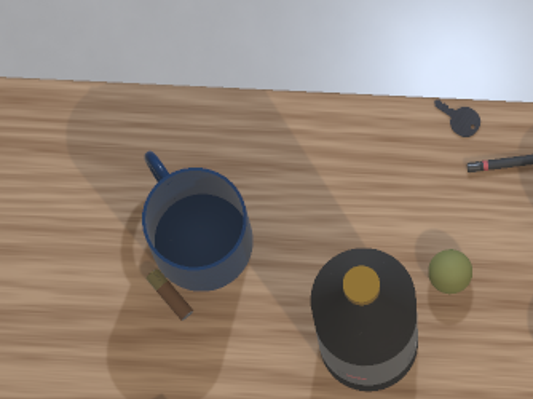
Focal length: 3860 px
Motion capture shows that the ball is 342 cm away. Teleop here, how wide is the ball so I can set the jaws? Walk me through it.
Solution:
Depth ≈ 342.0 cm (given)
Opposite edges: (428, 271), (471, 271)
Size in the image = 471 - 428 = 43 px
Physical size = depth × size in the image / focal length = 342.0 × 43 / 3860 = 3.8 cm
